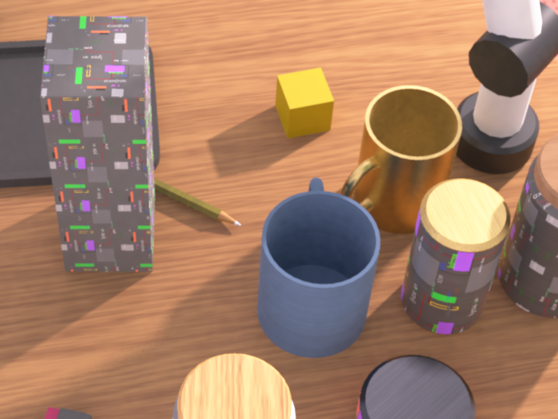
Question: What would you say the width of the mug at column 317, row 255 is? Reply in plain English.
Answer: The true width of the mug at column 317, row 255 is 84 millimeters.

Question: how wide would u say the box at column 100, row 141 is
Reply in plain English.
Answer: The box at column 100, row 141 measures 75 millimeters across.

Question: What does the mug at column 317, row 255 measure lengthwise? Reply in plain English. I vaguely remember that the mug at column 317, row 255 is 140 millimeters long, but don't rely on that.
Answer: The overall length of the mug at column 317, row 255 works out to 130 millimeters.

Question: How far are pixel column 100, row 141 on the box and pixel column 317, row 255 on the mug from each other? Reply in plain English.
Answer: The segment joining pixel column 100, row 141 on the box and pixel column 317, row 255 on the mug has a length of 221 millimeters.

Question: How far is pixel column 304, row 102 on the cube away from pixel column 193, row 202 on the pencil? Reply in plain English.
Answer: The 3D distance between pixel column 304, row 102 on the cube and pixel column 193, row 202 on the pencil comes to 129 millimeters.

